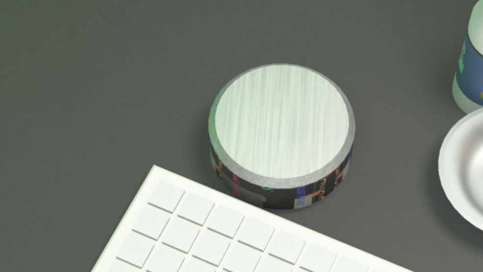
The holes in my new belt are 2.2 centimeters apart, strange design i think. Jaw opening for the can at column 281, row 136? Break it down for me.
Depth ≈ 66.2 cm
Opposite edges: (209, 136), (354, 136)
Apparent span = 354 - 209 = 145 px
Focal length ≈ 1160 px
Physical span = depth * apparent span / focal length = 66.2 * 145 / 1160 = 8.3 cm
